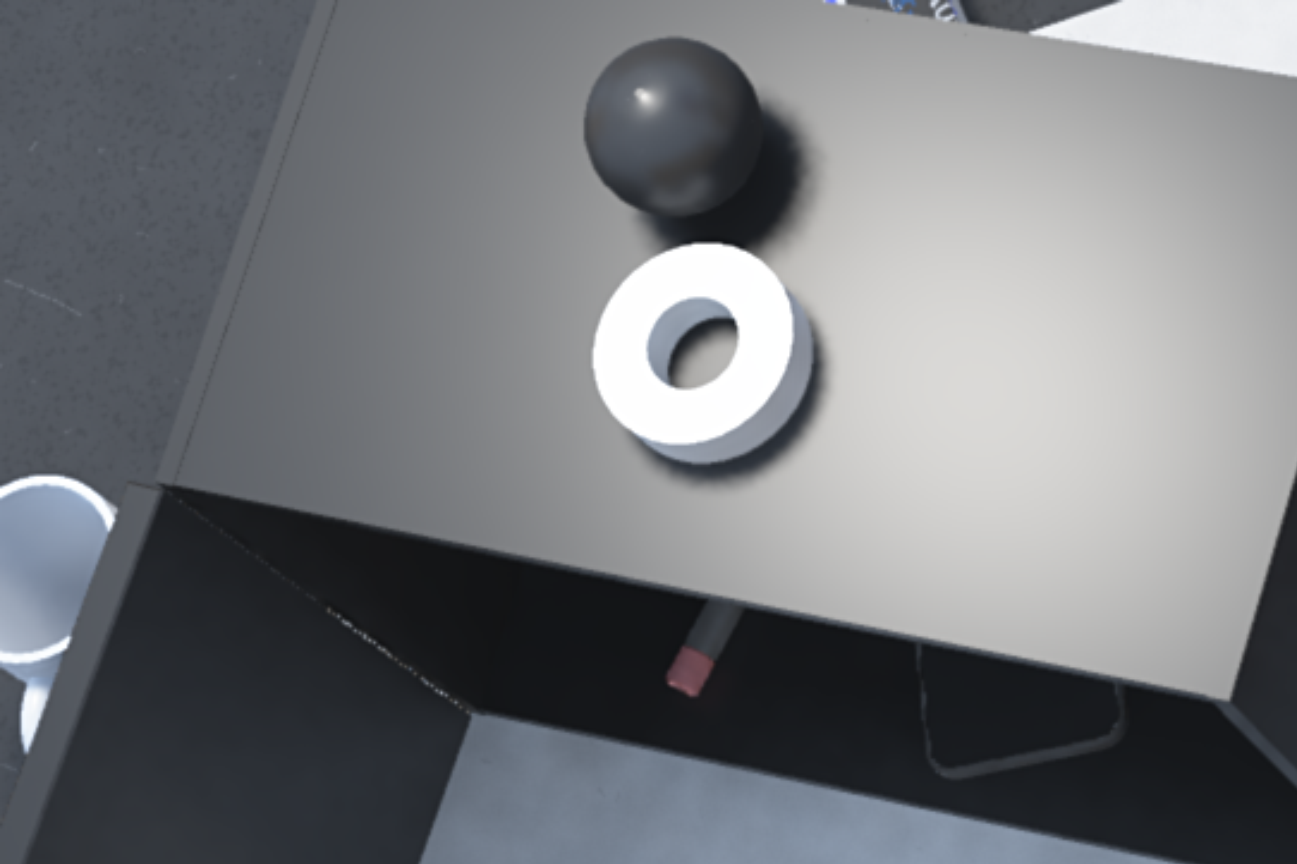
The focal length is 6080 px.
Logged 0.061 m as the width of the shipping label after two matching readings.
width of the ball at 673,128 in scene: 0.06 m
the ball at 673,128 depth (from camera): 1.89 m
